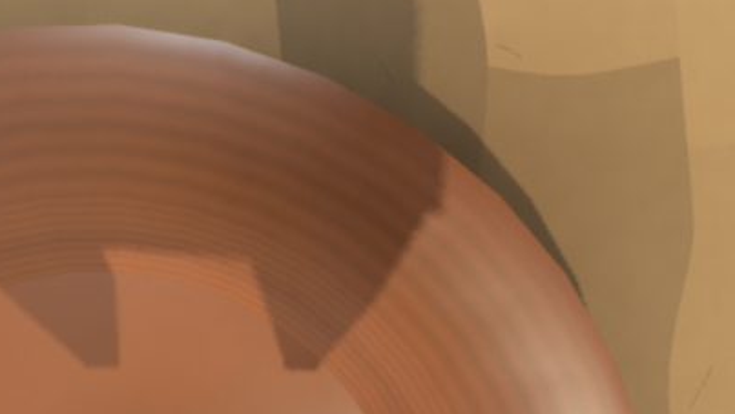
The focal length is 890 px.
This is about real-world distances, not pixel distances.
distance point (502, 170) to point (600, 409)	4.1 cm.
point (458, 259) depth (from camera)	13.9 cm.
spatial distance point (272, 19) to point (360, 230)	3.8 cm.
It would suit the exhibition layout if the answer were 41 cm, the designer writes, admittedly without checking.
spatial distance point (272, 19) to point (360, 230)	3.8 cm.
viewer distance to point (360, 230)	13.9 cm.
